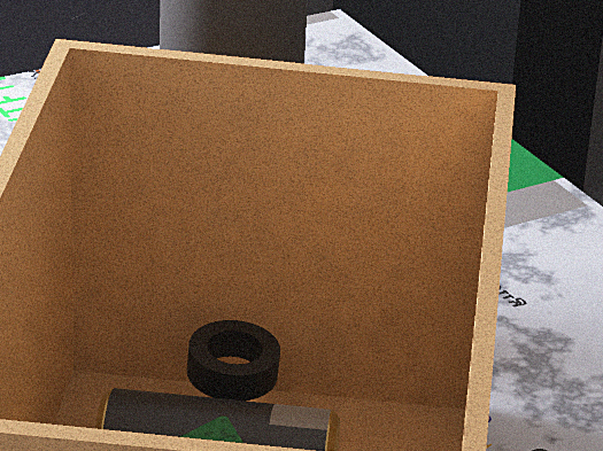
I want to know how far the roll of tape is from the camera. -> It's roughly 1.34 meters from the lens.
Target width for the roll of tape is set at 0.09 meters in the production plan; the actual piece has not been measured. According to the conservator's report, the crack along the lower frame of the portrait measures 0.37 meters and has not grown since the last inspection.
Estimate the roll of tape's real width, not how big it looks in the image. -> 0.05 meters
